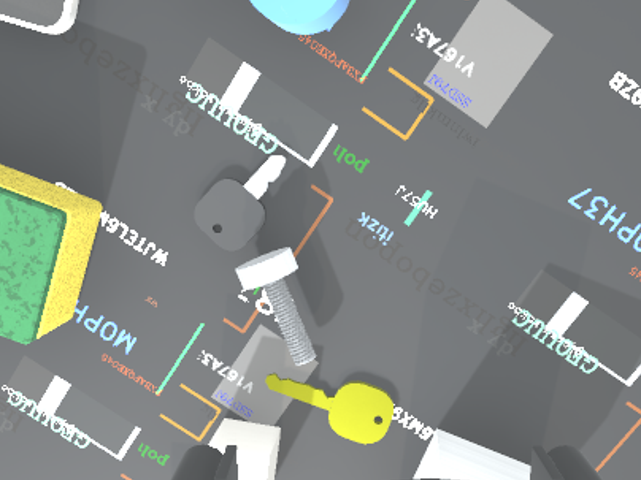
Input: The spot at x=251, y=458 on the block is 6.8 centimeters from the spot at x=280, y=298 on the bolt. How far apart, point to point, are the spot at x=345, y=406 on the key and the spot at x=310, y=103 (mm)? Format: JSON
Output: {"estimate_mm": 129}
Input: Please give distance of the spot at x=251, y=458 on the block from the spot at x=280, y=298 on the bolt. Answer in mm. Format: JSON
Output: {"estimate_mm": 68}
